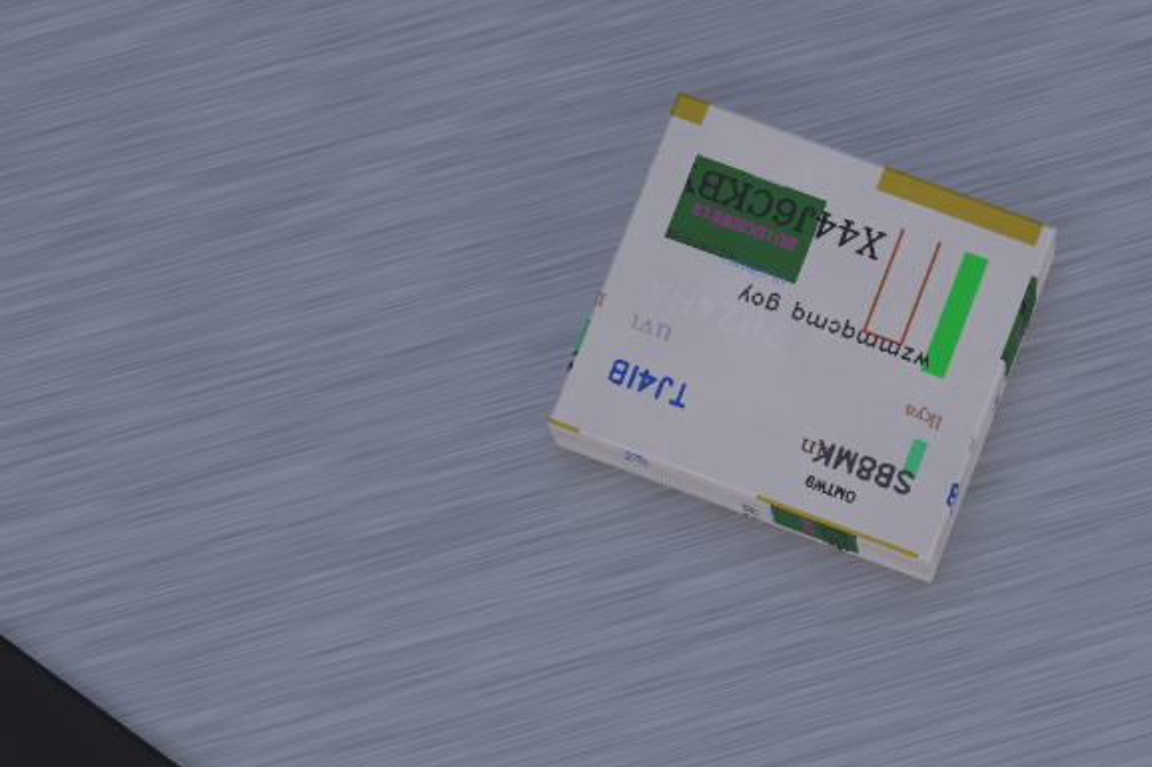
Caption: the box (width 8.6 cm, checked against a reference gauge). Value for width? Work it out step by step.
Actual span = 8.6 cm (as stated)
So the width is 8.6 cm.
